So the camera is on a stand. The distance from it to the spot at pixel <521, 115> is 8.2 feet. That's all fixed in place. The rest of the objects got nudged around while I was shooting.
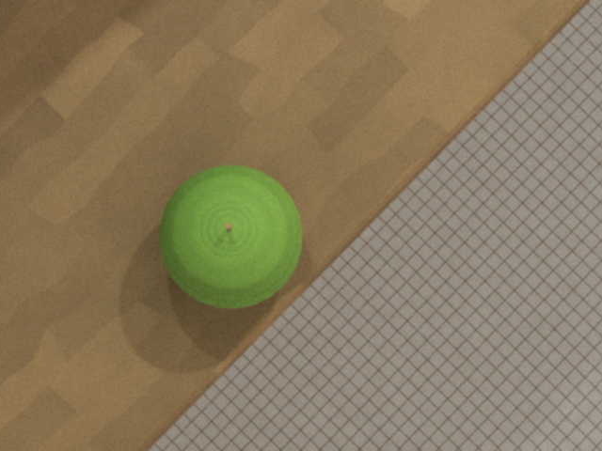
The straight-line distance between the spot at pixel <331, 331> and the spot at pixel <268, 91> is 3.4 feet.
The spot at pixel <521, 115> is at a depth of 8.2 feet.
